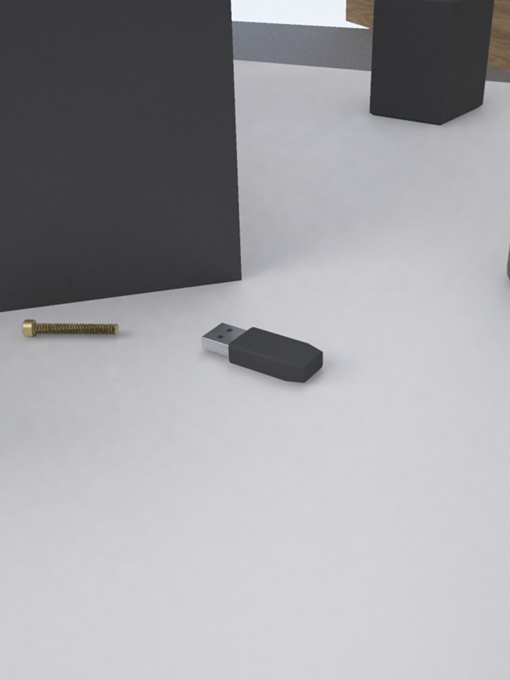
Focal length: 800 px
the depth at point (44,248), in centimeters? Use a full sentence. The camera sees point (44,248) at a depth of 29.3 cm.
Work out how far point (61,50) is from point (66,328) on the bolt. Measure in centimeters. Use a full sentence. The Euclidean distance from point (66,328) on the bolt to point (61,50) measures 9.2 cm.
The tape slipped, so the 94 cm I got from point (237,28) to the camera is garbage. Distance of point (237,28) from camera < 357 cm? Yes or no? no
